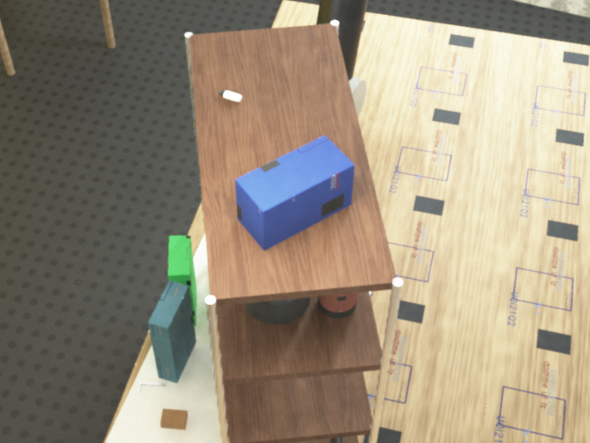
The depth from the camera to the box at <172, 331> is 1.52m.
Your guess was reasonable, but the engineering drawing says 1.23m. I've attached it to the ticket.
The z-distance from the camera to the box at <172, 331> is 1.23m.
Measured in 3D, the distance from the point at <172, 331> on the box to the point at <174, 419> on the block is 0.13m.
